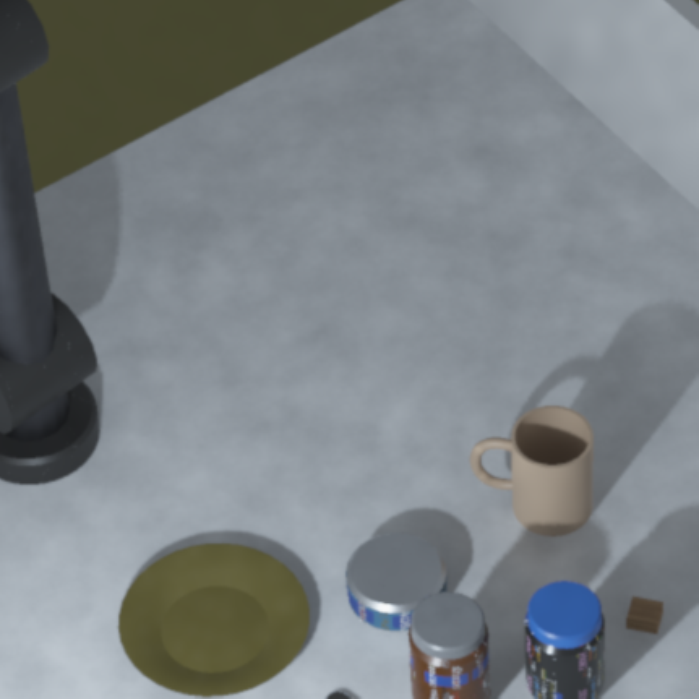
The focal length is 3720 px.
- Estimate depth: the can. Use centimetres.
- 314 cm
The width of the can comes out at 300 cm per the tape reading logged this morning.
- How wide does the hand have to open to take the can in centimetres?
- About 9 cm, going by the photo. Is 300 cm a typo?
